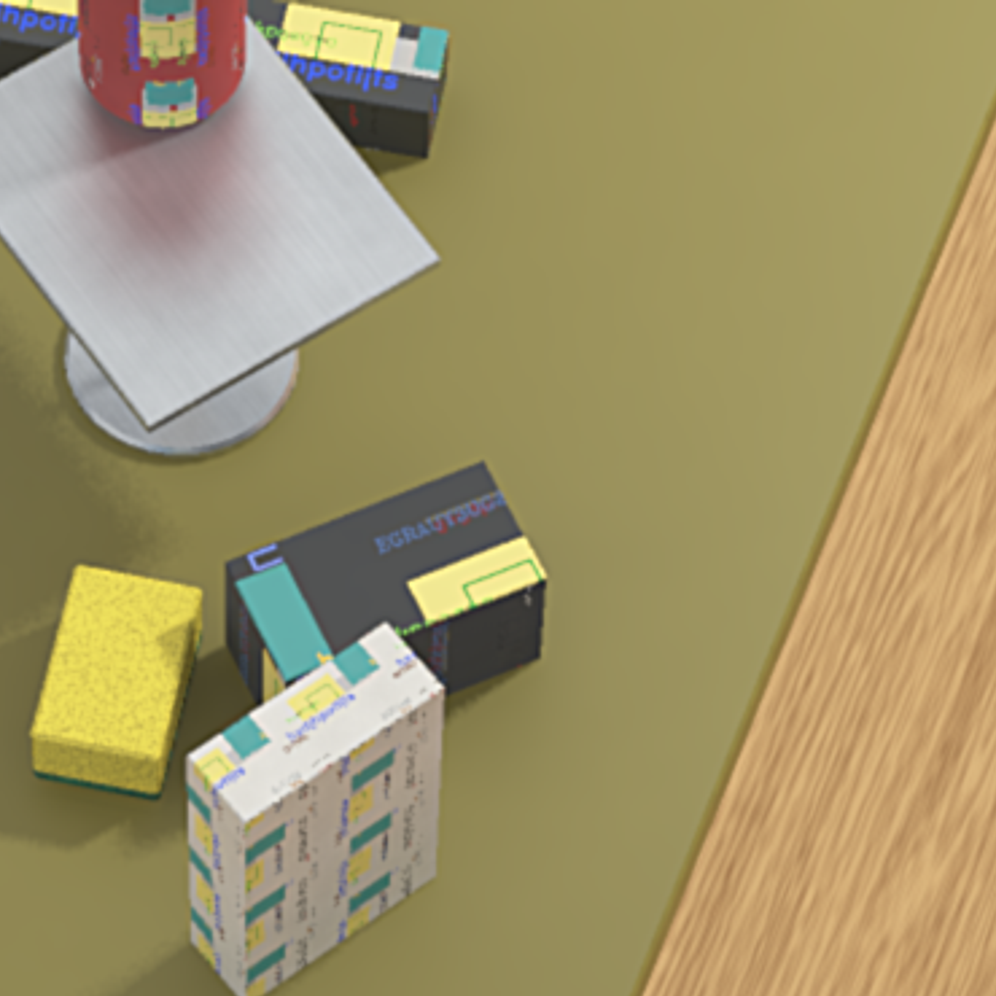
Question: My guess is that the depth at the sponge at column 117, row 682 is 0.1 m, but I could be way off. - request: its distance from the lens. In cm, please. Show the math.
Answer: Physical size ≈ 9.2 cm
Edges: (90, 788), (142, 579)
Apparent size = √((142 − 90)² + (788 − 579)²) = 215 px
Focal length ≈ 6920 px
Distance from the camera = focal length × physical size ÷ apparent size = 6920 × 9.2 ÷ 215 = 296.1 cm
